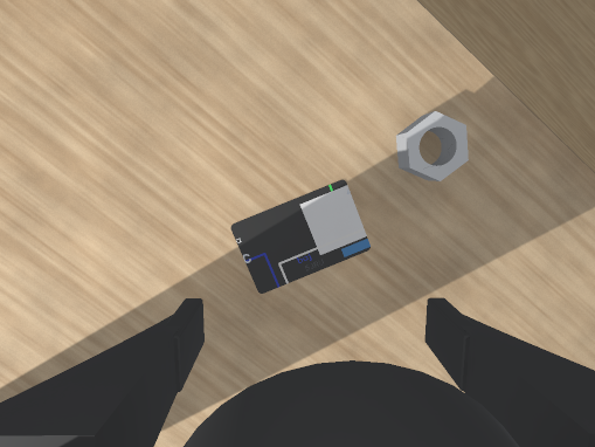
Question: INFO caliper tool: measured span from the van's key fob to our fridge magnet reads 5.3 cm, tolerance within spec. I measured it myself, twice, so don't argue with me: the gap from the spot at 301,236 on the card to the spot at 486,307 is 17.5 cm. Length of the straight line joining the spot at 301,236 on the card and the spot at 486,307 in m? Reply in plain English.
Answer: Based on your figure, 0.175 metres.

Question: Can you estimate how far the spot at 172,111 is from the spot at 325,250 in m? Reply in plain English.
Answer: I get 0.164 metres.

